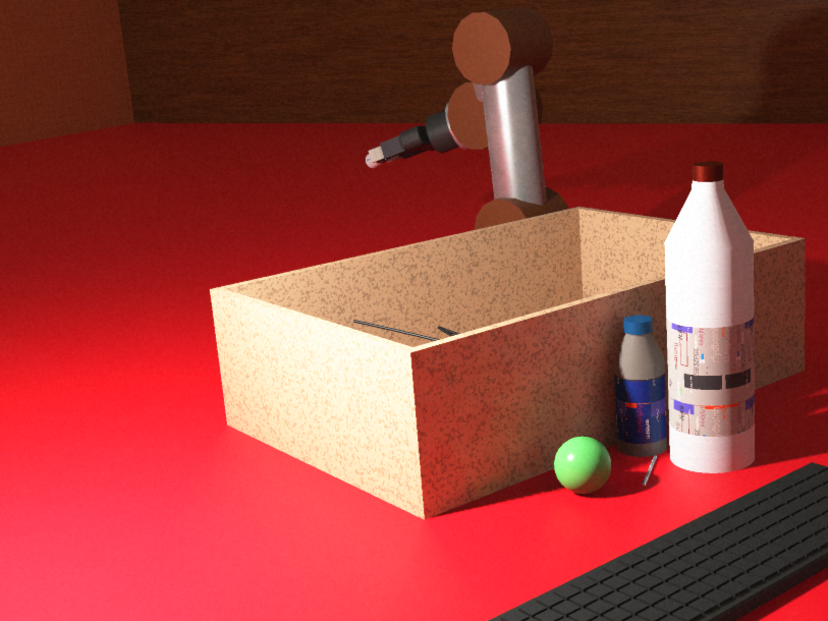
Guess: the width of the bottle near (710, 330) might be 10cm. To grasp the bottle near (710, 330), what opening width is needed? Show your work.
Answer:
Depth ≈ 124.2 cm
Endpoints: (666, 318), (752, 317)
Span in the image = sqrt((752 - 666)^2 + (318 - 317)^2) = 86 px
Focal length ≈ 1240 px
Actual span = depth * span in the image / focal length = 124.2 * 86 / 1240 = 8.6 cm
